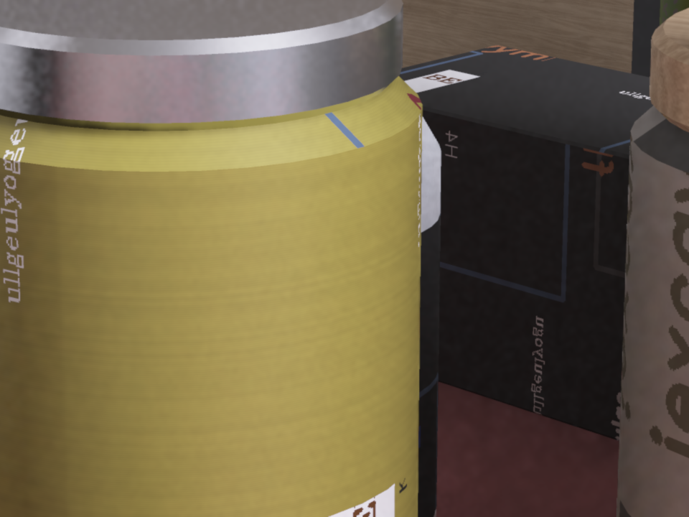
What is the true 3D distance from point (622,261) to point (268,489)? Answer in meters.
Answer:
0.227 meters
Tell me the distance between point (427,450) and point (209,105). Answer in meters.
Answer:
0.167 meters
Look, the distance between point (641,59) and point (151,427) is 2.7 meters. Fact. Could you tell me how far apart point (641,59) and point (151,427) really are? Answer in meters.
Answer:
2.7 meters
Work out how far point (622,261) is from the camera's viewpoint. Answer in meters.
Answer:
0.65 meters
